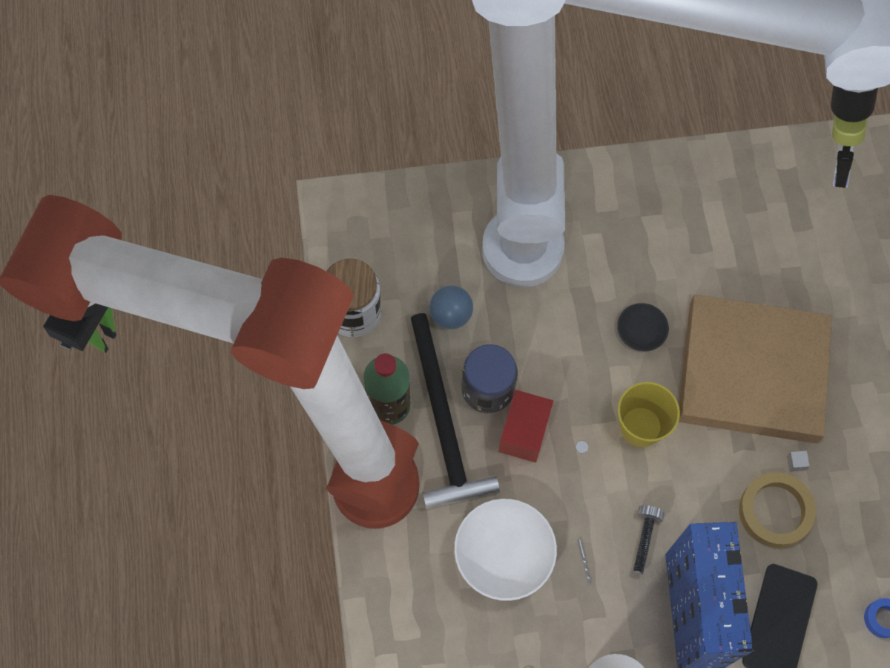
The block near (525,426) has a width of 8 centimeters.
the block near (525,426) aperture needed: 8 centimeters
